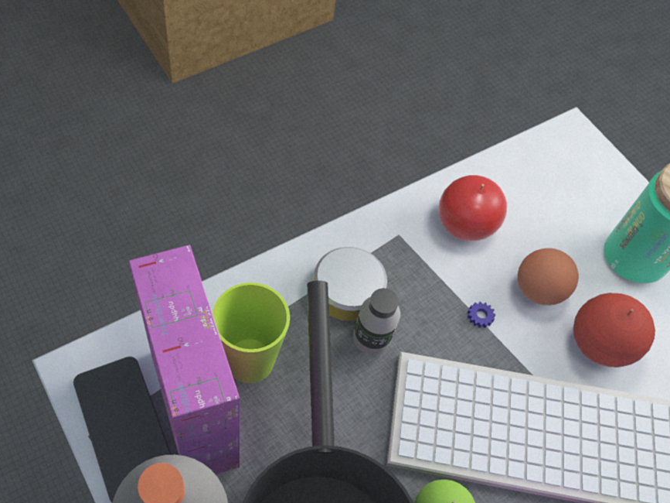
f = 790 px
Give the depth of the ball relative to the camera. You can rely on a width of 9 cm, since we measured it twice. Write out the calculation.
Real size = 9.0 cm (your figure)
Opposite edges: (527, 297), (569, 255)
Size in pixels = sqrt((569 - 527)^2 + (297 - 255)^2) = 59 px
Distance from the camera = focal length * real size / size in pixels = 790 * 9.0 / 59 = 120.5 cm
